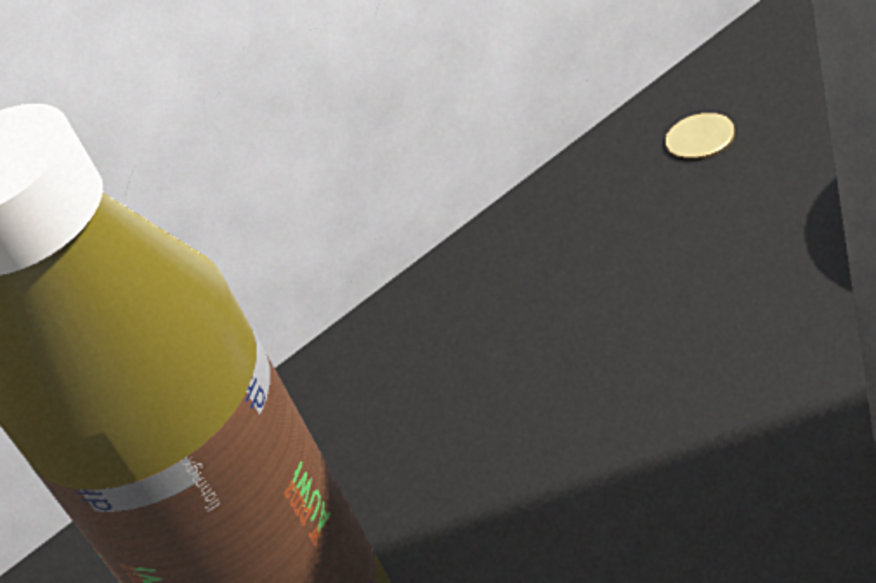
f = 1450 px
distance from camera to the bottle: 260 millimeters
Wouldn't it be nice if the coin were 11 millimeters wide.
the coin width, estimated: 18 millimeters
